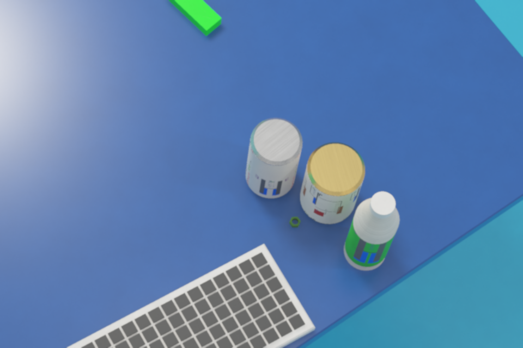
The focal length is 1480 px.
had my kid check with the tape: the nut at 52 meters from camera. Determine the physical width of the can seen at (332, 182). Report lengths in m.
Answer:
0.07 meters
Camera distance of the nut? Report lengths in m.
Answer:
About 1.96 meters, going by the photo. Is 52 meters a typo?
